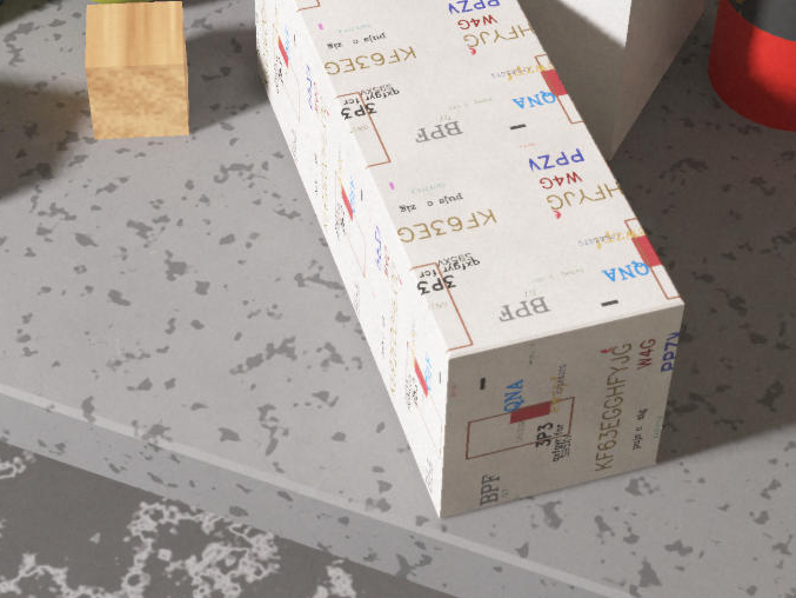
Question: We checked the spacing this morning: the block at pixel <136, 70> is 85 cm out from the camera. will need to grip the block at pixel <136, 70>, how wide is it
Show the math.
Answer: Distance = 85.0 cm (as stated)
Endpoints: (86, 72), (186, 68)
Size in pixels = √((186 − 86)² + (72 − 68)²) = 100 px
Focal length ≈ 1990 px
Actual size = distance × size in pixels ÷ focal length = 85.0 × 100 ÷ 1990 = 4.3 cm
